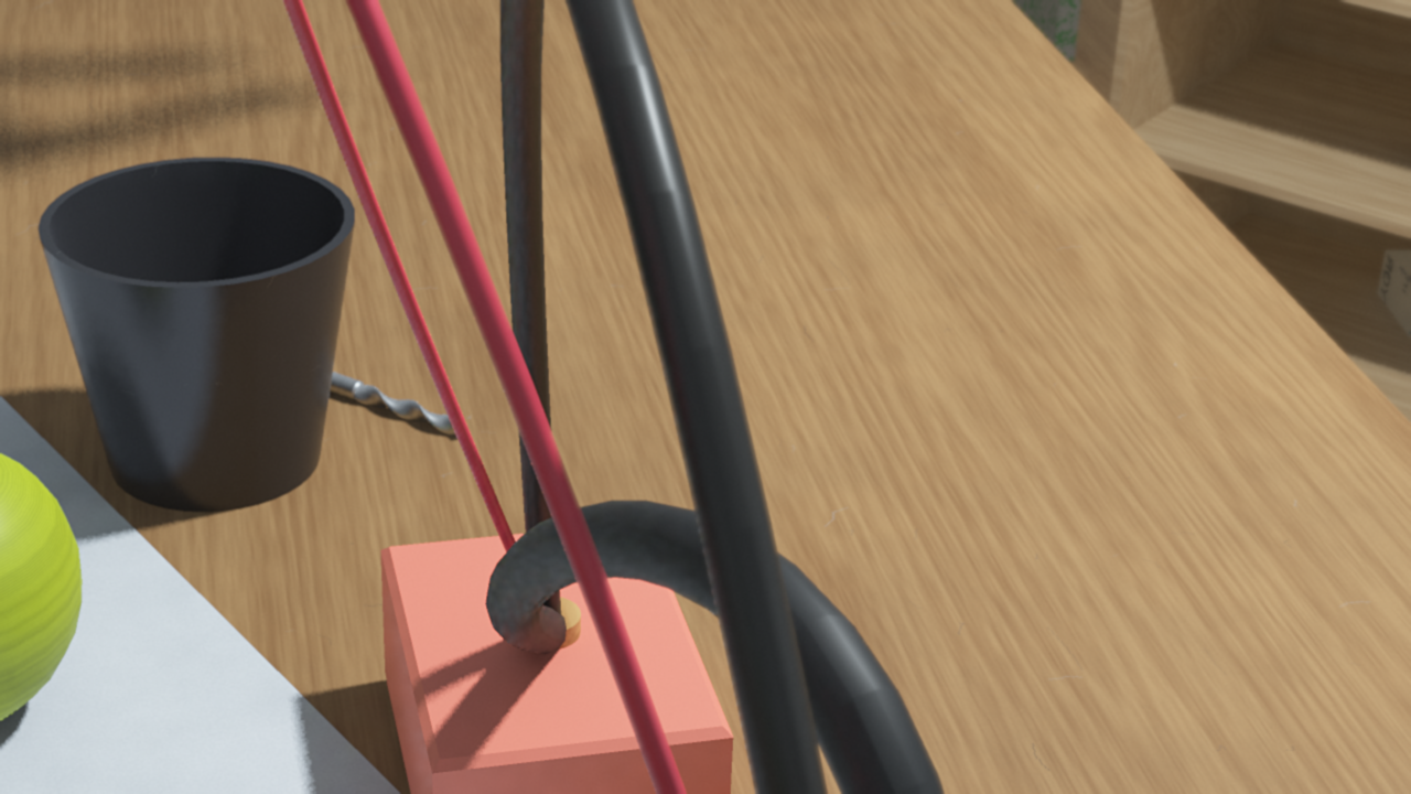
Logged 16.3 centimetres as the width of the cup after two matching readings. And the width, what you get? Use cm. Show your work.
Physical size = 16.3 cm (as stated)
No estimate is needed, so the answer is 16.3 cm.
